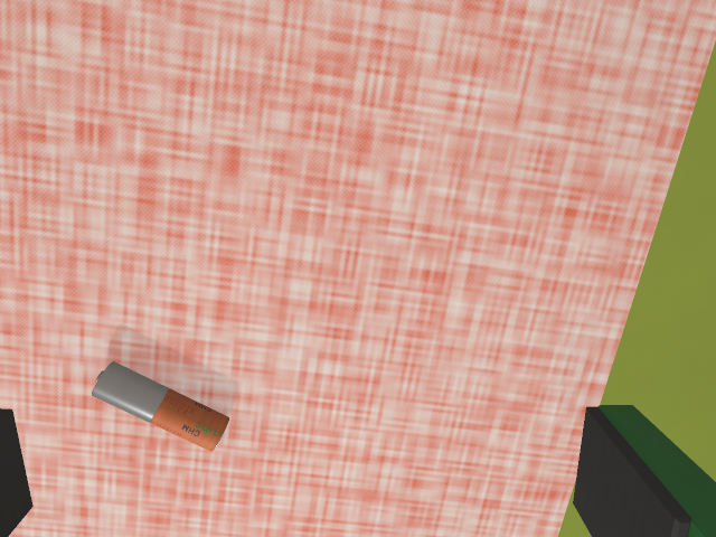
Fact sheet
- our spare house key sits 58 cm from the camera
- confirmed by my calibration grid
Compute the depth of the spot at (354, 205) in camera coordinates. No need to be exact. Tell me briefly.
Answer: It's roughly 19 cm from the lens.
